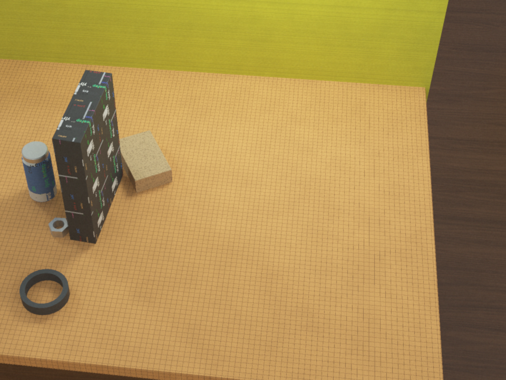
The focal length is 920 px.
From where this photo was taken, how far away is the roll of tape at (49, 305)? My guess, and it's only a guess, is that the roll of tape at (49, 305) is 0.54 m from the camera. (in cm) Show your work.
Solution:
Actual span ≈ 9.9 cm
Endpoints: (19, 292), (69, 292)
Span in pixels = 69 − 19 = 50 px
Depth = focal length × actual span ÷ span in pixels = 920 × 9.9 ÷ 50 = 182.2 cm
